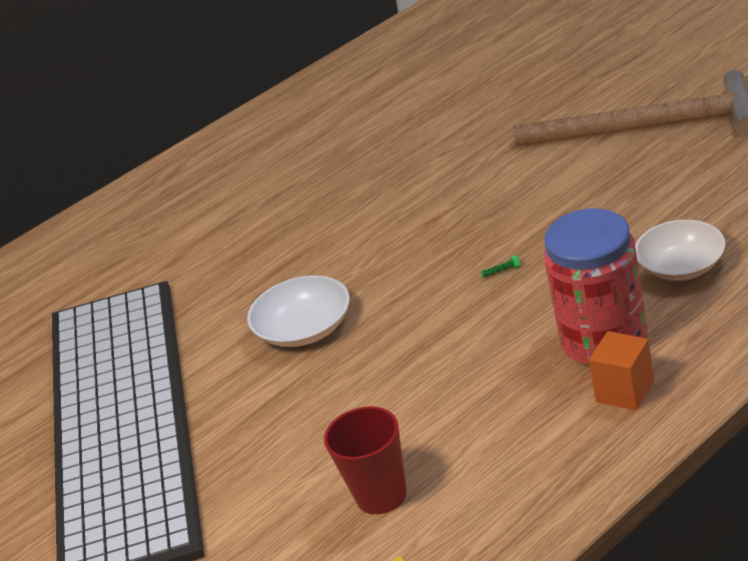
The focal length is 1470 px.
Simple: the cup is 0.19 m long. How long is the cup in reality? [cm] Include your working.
Real span ≈ 19.0 cm (given)
Answer: 19.0 cm
